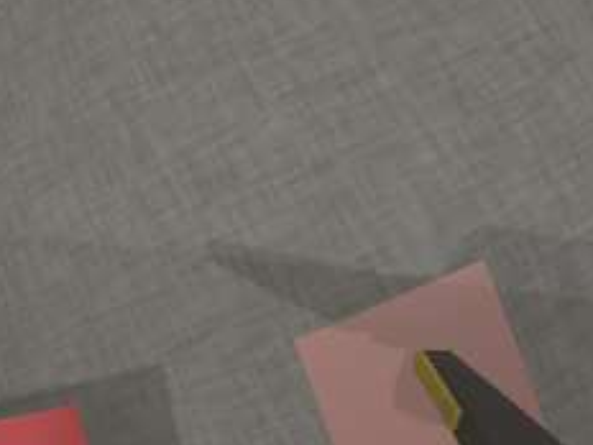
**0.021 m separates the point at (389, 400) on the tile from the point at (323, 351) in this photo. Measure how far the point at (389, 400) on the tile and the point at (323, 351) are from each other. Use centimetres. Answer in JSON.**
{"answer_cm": 2.1}

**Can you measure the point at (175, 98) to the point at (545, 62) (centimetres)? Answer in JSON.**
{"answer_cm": 10.5}

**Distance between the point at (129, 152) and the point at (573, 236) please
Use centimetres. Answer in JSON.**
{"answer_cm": 12.4}

